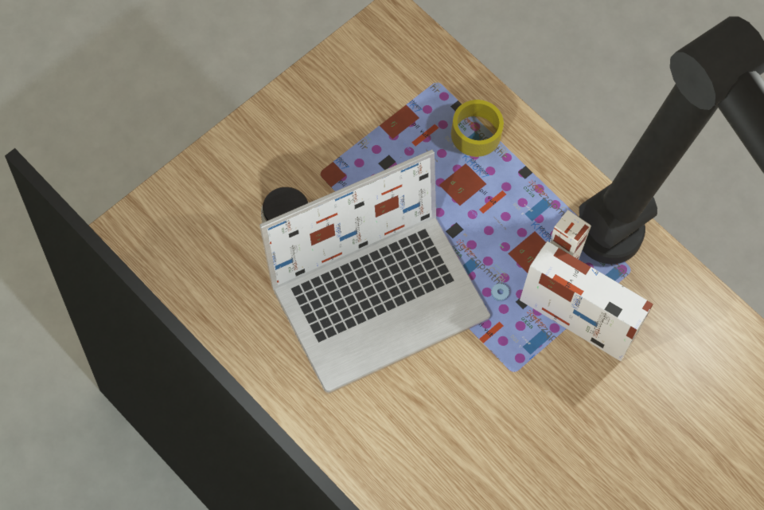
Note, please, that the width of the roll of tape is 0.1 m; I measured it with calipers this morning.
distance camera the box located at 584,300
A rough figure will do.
~2.8 m.
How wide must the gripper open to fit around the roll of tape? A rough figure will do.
0.1 m.
